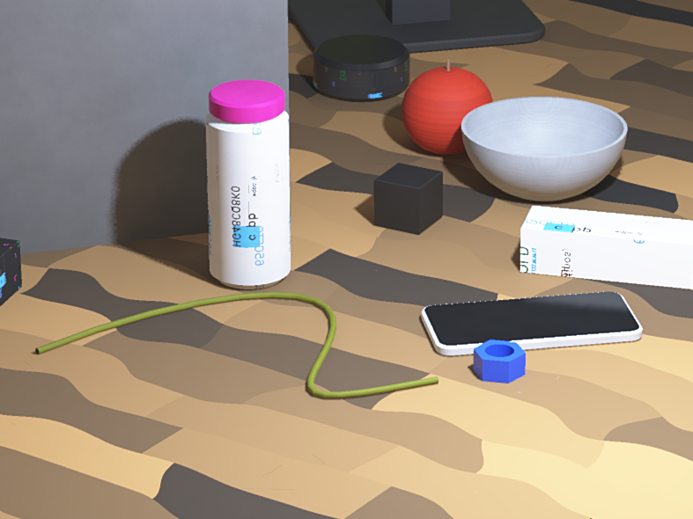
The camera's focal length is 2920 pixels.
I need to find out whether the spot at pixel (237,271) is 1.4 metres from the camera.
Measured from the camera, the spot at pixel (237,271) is 2.16 metres away.
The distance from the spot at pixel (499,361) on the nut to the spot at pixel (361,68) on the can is 0.55 metres.
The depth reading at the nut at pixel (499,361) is 2.02 metres.
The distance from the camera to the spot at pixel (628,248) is 2.17 metres.
